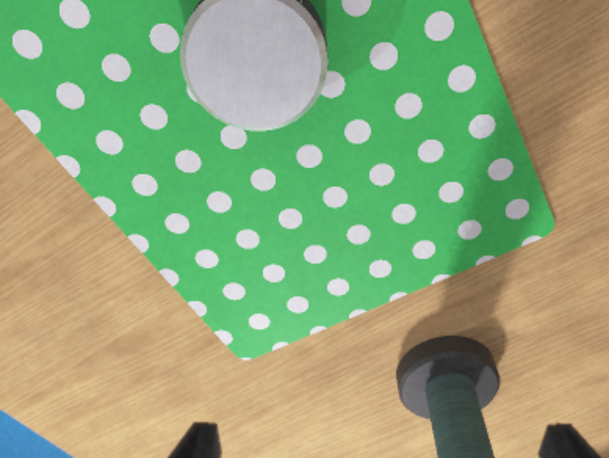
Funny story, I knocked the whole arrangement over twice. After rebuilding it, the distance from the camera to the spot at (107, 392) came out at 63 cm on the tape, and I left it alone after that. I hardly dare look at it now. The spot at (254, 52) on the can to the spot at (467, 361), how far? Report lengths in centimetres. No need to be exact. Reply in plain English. A string stretched from the spot at (254, 52) on the can to the spot at (467, 361) would measure 35 cm.
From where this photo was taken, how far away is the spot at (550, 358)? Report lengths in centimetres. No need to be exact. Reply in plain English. Relative to the camera, the spot at (550, 358) sits at a depth of 60 cm.
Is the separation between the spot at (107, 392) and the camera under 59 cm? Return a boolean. False
